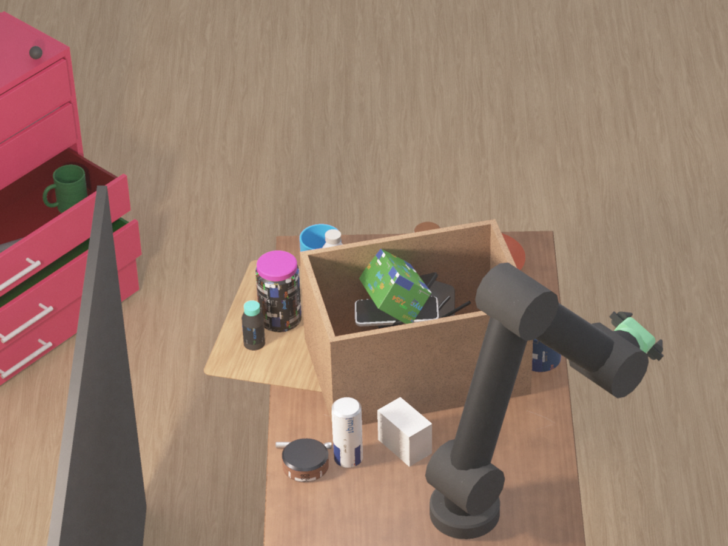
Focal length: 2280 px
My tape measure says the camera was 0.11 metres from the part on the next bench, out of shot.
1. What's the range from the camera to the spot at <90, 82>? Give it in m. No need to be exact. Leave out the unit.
6.5
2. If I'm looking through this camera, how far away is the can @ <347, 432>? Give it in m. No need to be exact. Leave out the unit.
4.1
